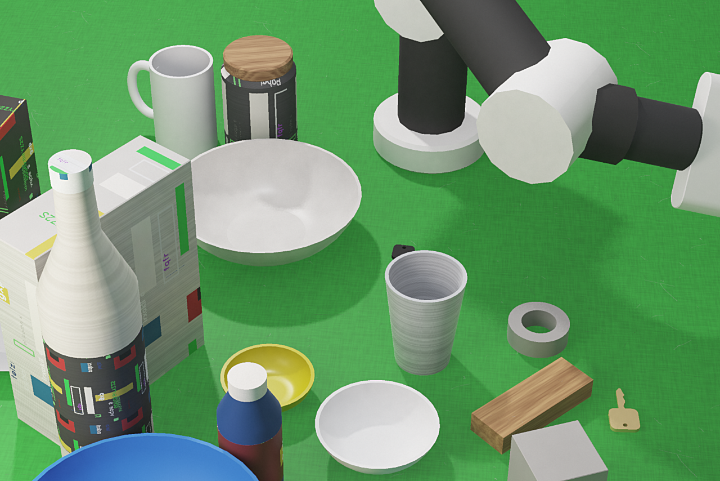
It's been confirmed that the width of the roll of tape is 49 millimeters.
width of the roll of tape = 49 millimeters.
